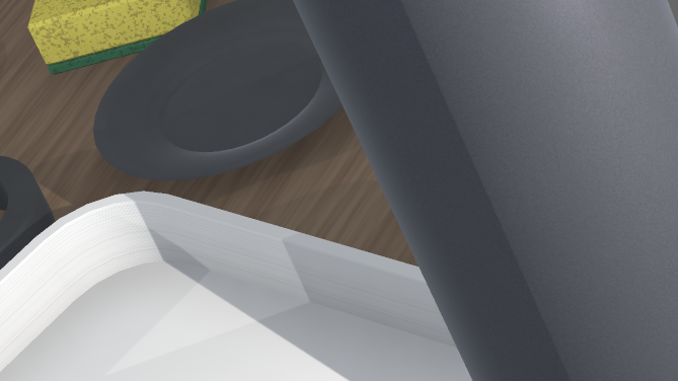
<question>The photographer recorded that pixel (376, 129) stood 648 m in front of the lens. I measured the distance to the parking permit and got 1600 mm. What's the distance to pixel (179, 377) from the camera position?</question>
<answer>1236 mm</answer>
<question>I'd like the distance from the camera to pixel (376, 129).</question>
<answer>Roughly 648 mm. The 648 m figure must have the wrong number or unit.</answer>
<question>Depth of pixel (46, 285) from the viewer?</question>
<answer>1297 mm</answer>
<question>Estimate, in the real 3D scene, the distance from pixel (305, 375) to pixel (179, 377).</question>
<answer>64 mm</answer>
